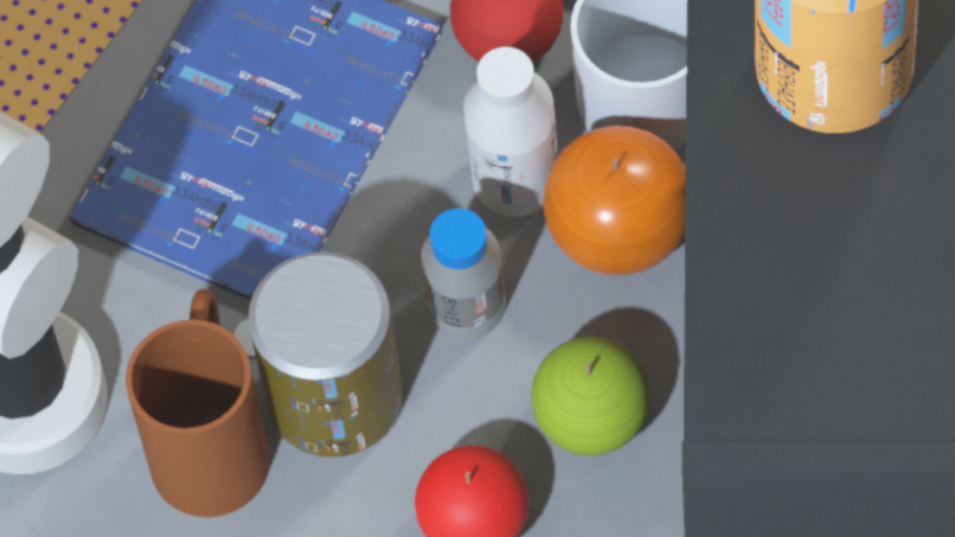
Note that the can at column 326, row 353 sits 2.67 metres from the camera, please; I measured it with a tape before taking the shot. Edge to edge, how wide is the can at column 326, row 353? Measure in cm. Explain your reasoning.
Depth ~ 267.0 cm (given)
Edges: (258, 370), (393, 339)
Span in pixels = sqrt((393 - 258)**2 + (370 - 339)**2) = 139 px
Focal length ~ 4820 px
Physical span = depth * span in pixels / focal length = 267.0 * 139 / 4820 = 7.7 cm
